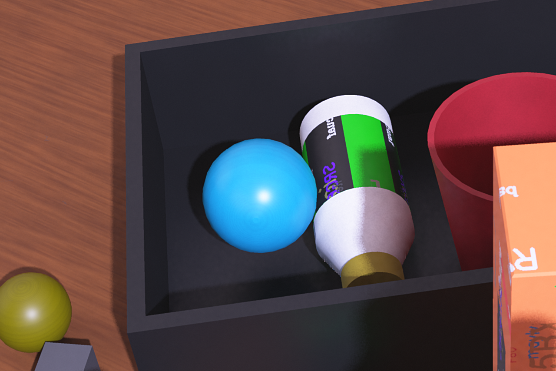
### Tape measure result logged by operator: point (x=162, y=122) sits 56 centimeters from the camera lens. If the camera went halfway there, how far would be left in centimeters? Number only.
28

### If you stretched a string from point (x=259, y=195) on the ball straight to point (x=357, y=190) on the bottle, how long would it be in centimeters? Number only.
4

